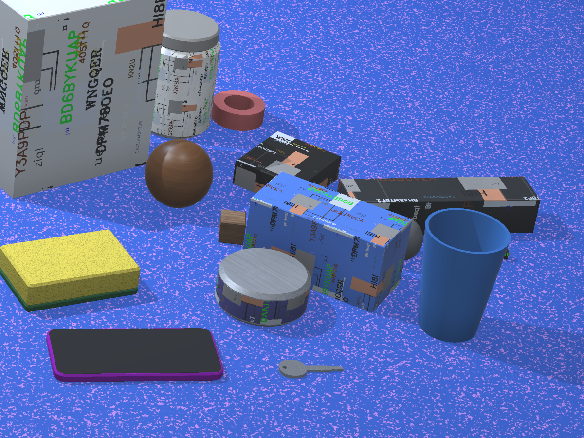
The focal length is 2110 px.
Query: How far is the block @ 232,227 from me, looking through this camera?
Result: 6.6 ft
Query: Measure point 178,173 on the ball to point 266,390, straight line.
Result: 0.9 ft
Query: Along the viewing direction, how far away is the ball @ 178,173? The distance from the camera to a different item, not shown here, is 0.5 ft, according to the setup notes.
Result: 6.6 ft
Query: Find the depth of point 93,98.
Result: 6.7 ft
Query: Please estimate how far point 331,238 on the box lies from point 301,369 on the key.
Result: 0.5 ft
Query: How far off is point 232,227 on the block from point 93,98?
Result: 0.6 ft
